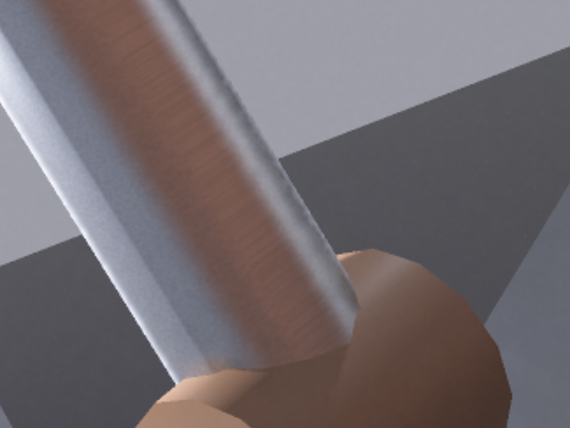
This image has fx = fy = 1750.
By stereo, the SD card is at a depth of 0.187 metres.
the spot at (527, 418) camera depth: 0.853 metres
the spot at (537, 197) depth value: 4.405 metres
